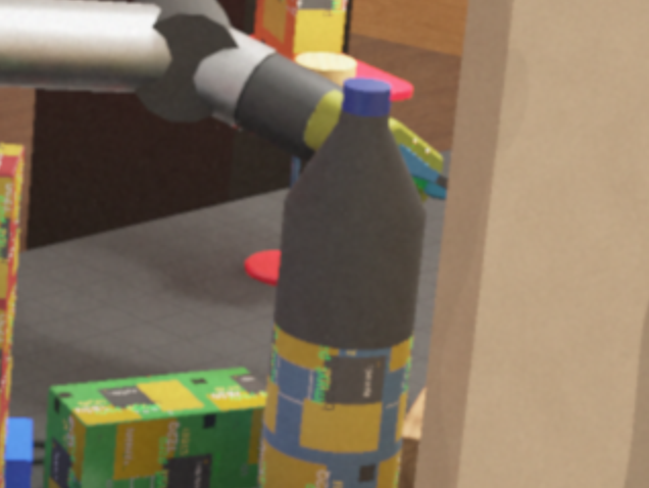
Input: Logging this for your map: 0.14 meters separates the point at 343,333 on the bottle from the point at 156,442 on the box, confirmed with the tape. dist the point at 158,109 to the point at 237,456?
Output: 0.25 meters
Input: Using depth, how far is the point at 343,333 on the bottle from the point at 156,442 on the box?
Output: 0.14 meters
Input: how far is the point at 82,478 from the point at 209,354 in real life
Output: 0.27 meters
